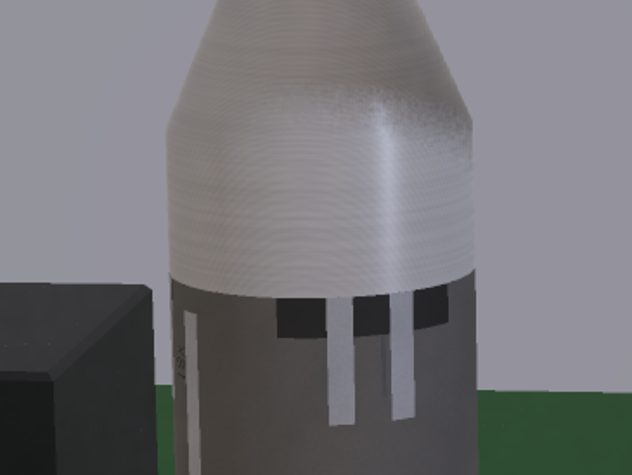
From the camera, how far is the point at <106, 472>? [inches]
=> approx. 85.8 inches
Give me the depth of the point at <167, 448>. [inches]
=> approx. 208 inches
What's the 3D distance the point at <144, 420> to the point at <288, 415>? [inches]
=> approx. 50.9 inches
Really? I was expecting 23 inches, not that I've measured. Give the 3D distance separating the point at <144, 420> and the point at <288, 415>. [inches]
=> approx. 50.9 inches
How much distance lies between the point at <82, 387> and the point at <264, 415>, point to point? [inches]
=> approx. 45.1 inches
